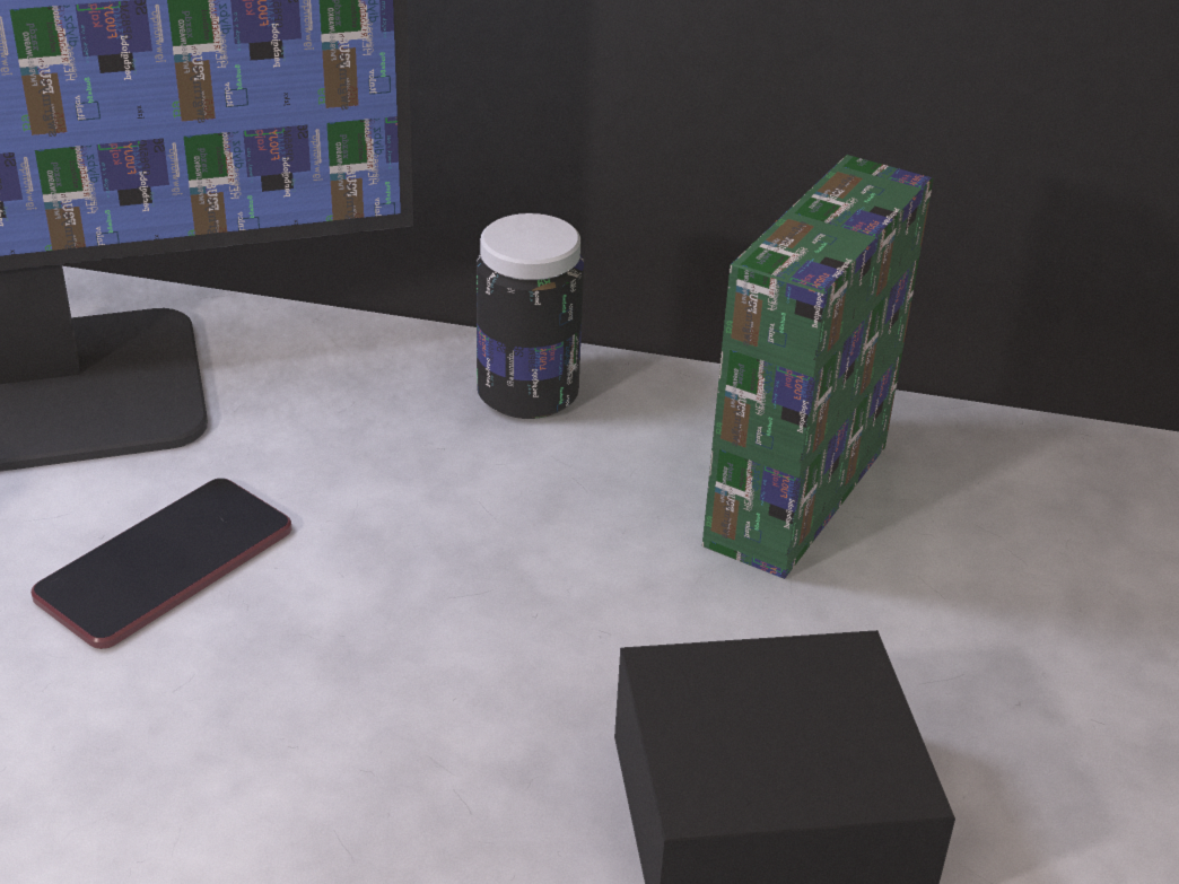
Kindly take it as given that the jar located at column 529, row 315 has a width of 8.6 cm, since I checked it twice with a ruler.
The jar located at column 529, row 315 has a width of 8.6 cm.
